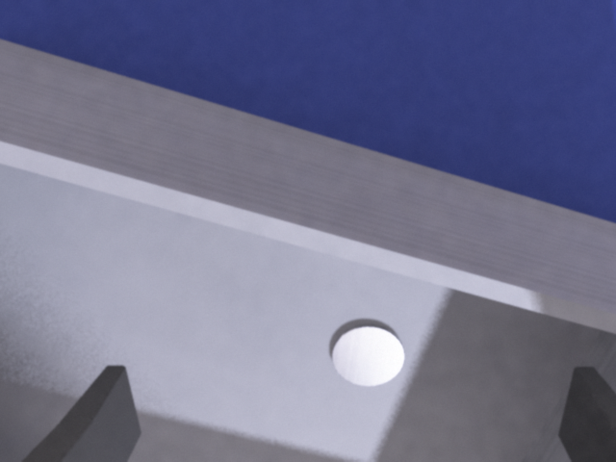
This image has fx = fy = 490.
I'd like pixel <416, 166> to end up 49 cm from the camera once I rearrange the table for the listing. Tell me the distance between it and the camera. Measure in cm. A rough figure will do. 14 cm
